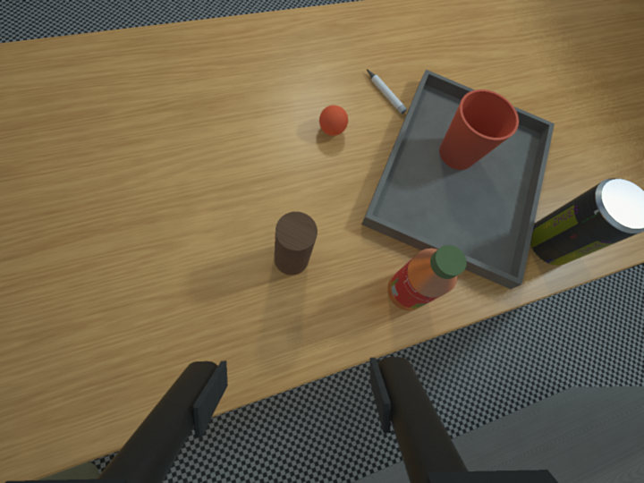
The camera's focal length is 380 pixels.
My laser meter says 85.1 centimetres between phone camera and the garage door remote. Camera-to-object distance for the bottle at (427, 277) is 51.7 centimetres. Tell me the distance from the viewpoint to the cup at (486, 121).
The depth of the cup at (486, 121) is 71.5 centimetres.
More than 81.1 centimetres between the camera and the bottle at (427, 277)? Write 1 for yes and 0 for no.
0
